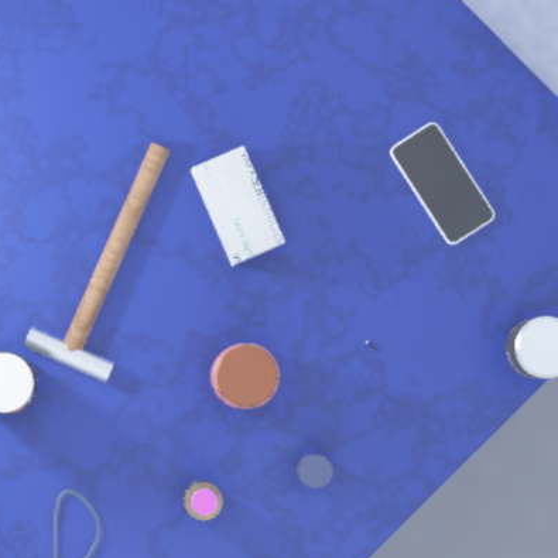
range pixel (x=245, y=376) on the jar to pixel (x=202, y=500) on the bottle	0.16 metres.
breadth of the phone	0.07 metres.
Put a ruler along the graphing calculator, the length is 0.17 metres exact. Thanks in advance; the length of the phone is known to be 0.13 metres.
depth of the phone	4.02 metres.
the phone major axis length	0.13 metres.
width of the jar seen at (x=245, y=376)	0.08 metres.
